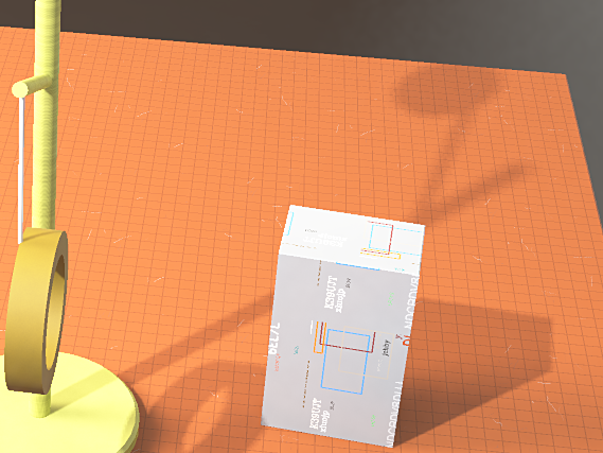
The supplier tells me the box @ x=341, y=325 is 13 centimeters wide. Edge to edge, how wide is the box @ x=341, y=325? 13 centimeters
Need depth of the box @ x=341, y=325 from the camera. 165.8 centimeters
